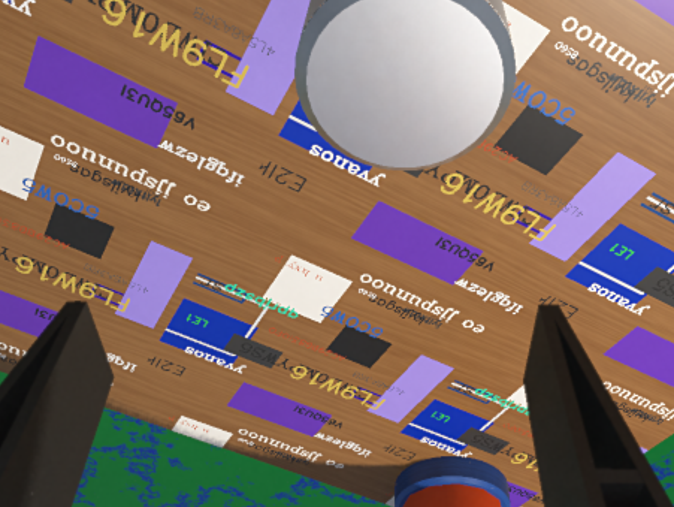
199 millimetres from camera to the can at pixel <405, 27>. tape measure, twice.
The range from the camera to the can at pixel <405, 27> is 199 millimetres.
